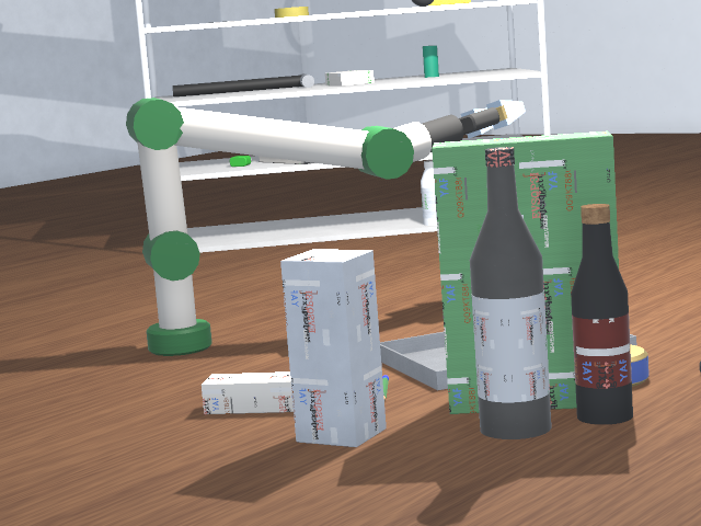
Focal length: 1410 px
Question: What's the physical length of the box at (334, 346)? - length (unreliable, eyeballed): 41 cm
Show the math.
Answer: Distance from the camera ≈ 149.5 cm
Endpoints: (326, 250), (341, 445)
Size in pixels = √((341 − 326)² + (445 − 250)²) = 196 px
Real size = distance from the camera × size in pixels ÷ focal length = 149.5 × 196 ÷ 1410 = 20.8 cm
